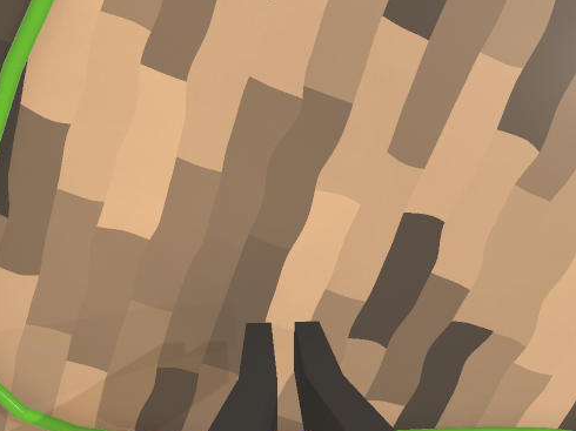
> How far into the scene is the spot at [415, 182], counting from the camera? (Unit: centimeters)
15.8 cm
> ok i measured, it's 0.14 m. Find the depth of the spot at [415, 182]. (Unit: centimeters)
14 cm
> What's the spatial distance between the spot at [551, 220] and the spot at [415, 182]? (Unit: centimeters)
4.4 cm
